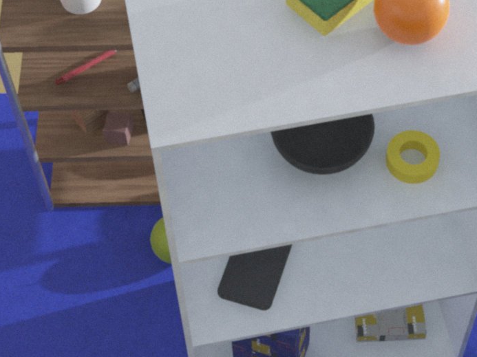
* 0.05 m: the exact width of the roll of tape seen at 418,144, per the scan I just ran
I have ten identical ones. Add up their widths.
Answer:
0.5 m
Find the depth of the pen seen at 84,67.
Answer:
About 1.43 m
